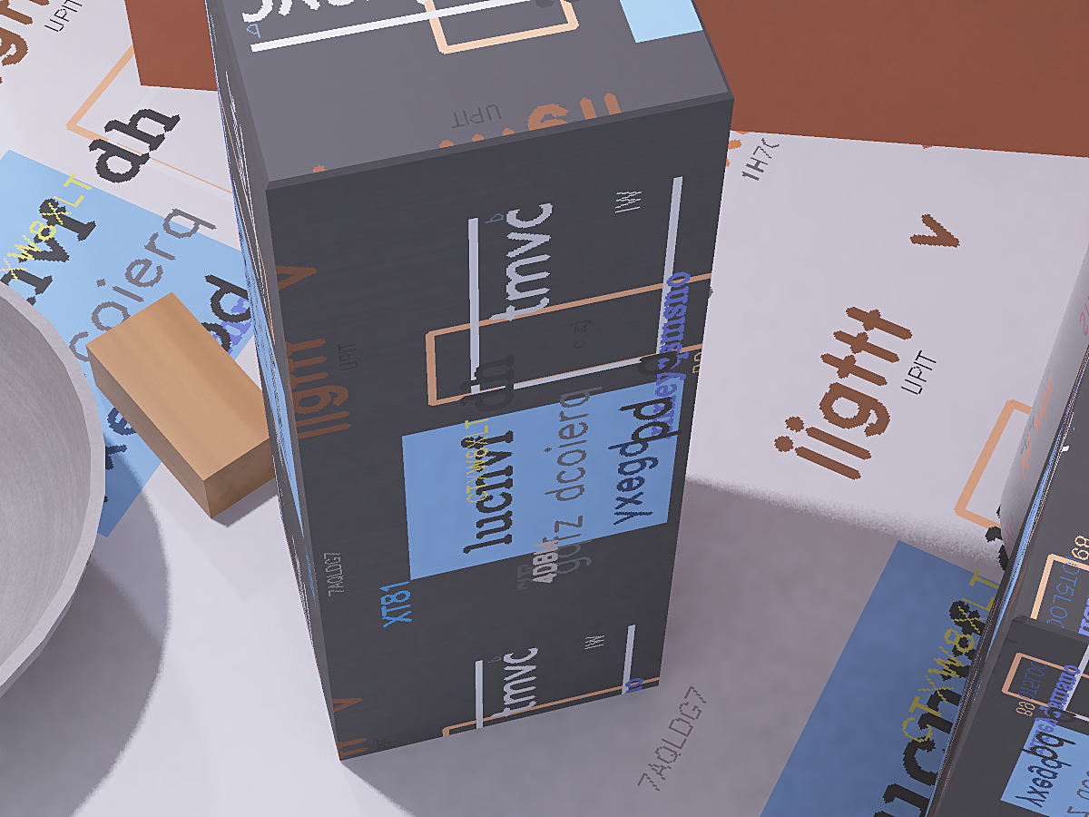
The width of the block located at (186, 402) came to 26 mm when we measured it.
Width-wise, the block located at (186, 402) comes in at 26 mm.
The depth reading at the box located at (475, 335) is 354 mm.
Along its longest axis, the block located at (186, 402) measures 46 mm.
